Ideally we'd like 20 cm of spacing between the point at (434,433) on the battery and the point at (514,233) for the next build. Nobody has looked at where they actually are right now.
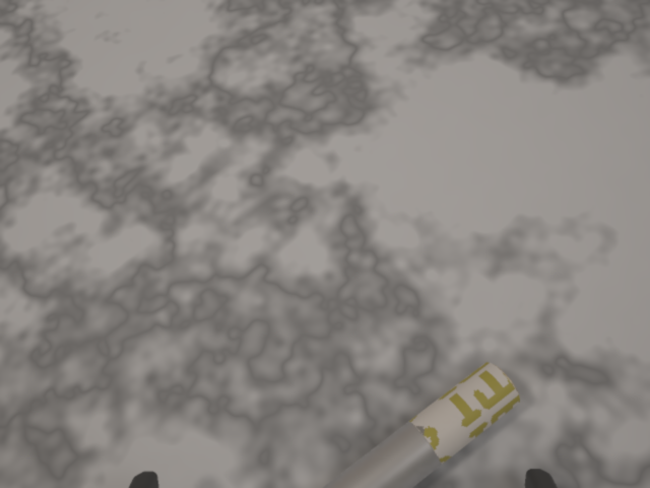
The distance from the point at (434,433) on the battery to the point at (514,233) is 5.6 cm.
